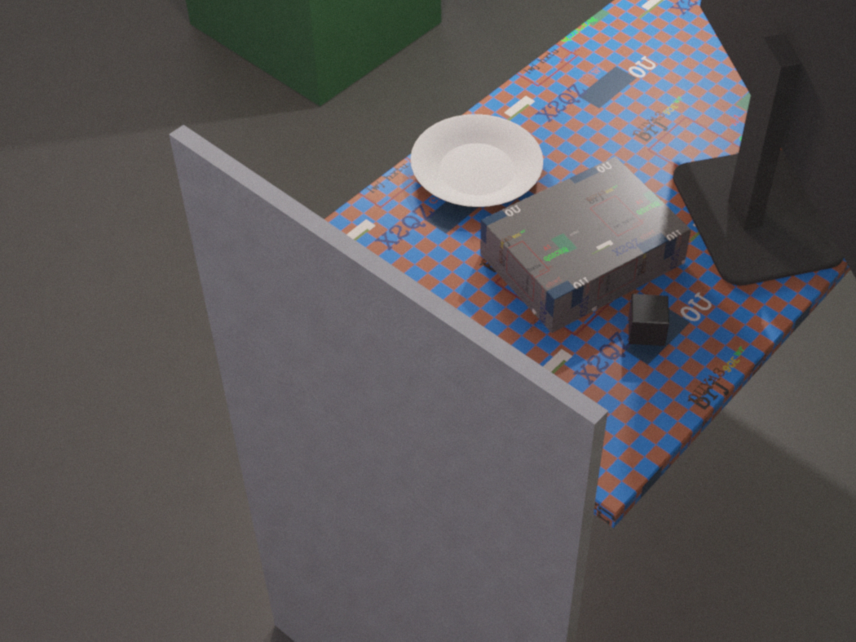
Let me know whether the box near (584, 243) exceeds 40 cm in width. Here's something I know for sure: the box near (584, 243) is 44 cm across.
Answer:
Yes
